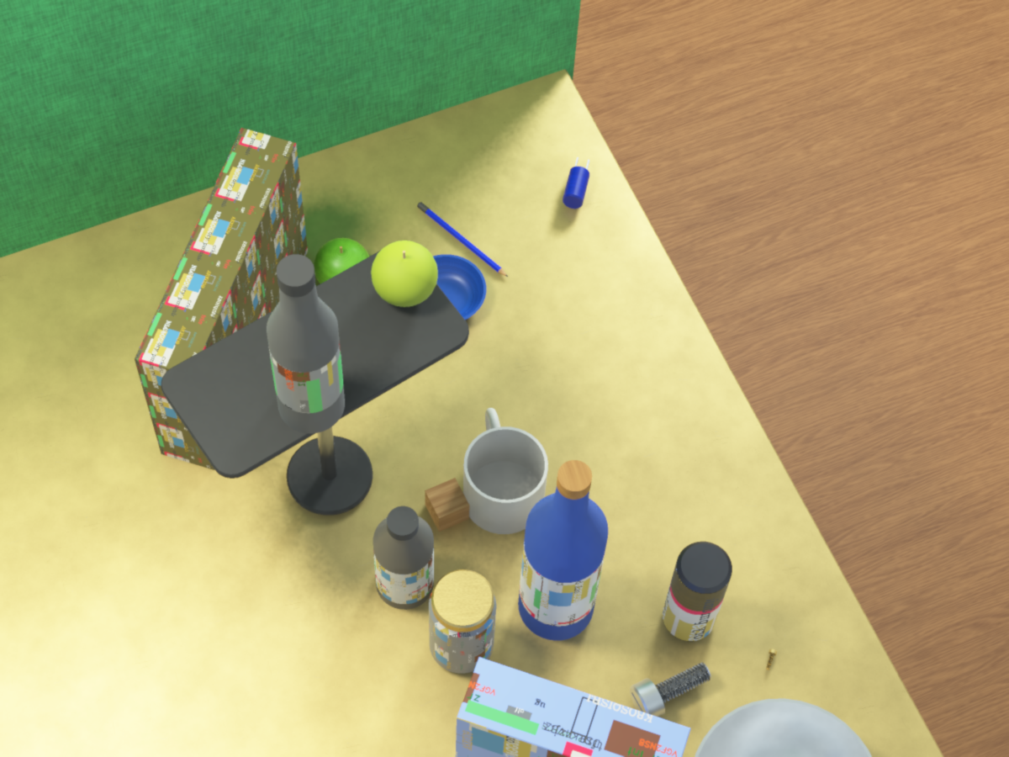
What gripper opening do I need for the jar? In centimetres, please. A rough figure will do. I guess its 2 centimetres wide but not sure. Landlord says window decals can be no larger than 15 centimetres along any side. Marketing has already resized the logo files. About 6 centimetres.
